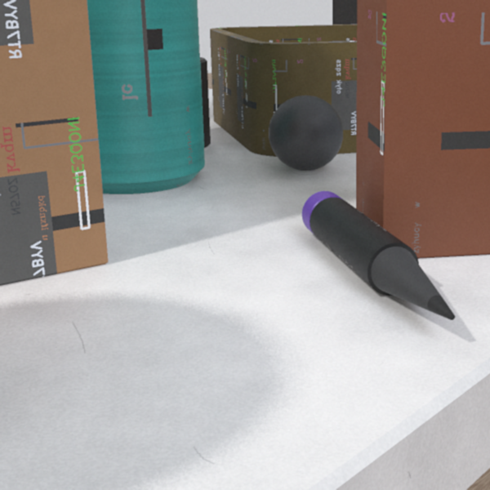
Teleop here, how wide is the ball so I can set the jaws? The ball: about 32 millimetres.
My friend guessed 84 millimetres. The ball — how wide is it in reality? Around 32 millimetres, I'd say.
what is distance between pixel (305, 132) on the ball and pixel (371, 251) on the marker Around 147 millimetres, point to point.
